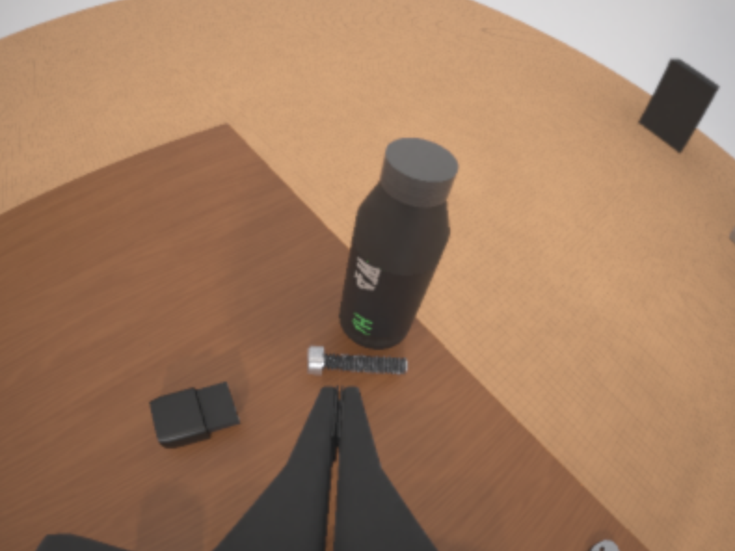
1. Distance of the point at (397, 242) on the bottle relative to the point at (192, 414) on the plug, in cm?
12.4 centimetres
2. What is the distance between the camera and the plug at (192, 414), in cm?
17.4 centimetres
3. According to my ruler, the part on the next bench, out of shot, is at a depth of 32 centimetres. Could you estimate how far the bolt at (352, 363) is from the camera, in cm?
21 centimetres
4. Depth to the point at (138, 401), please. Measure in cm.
18.6 centimetres
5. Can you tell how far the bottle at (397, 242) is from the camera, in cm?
16.6 centimetres
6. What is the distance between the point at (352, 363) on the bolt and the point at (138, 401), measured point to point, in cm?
11.8 centimetres
